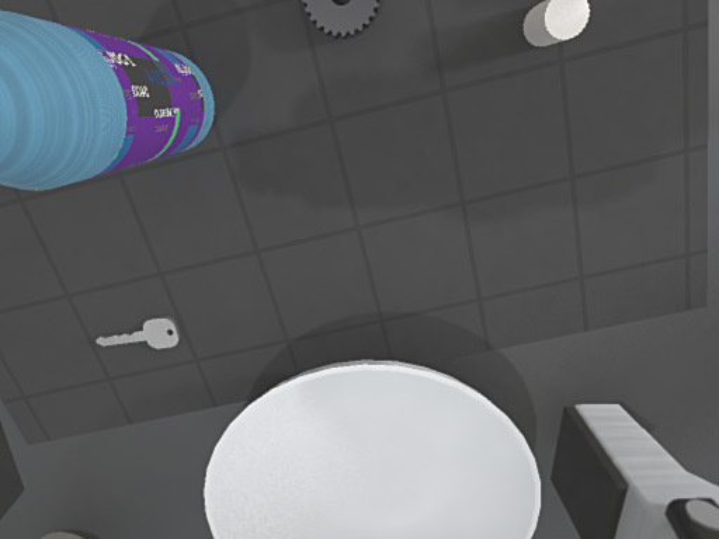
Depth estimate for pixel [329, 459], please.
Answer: The depth is 11.7 inches.
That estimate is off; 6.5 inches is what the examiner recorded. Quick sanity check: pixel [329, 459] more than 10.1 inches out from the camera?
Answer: No.
